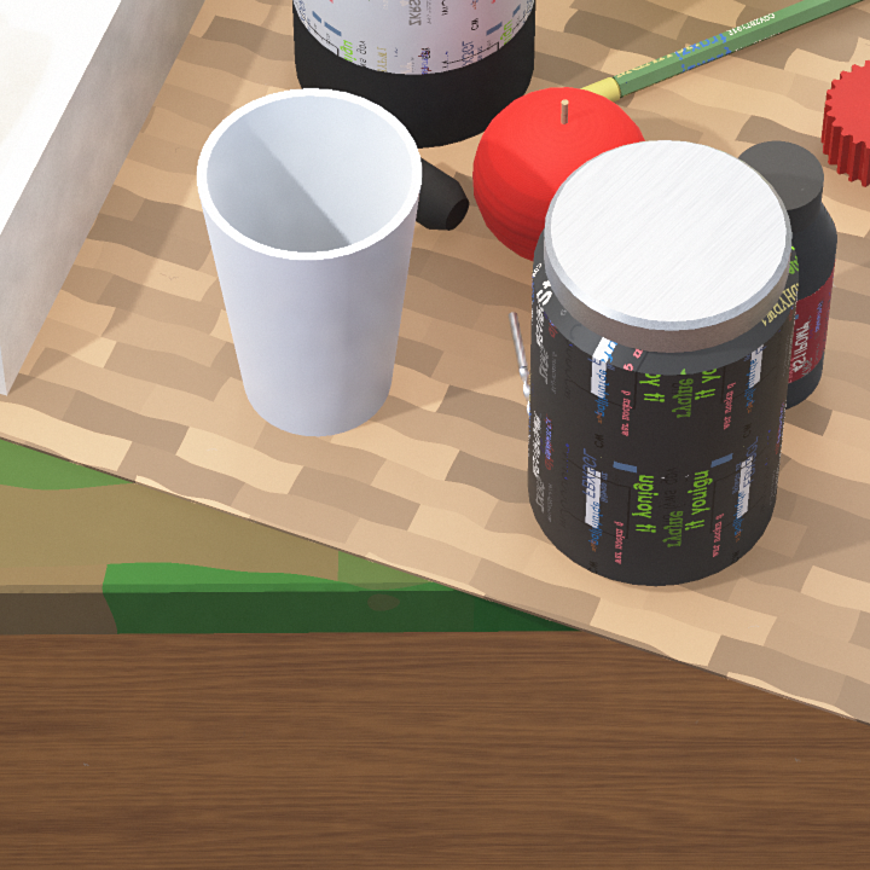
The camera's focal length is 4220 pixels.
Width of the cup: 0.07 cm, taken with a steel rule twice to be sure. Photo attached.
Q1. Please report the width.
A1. That 0.07 cm doesn't fit this picture. I'd estimate 0.07 metres.

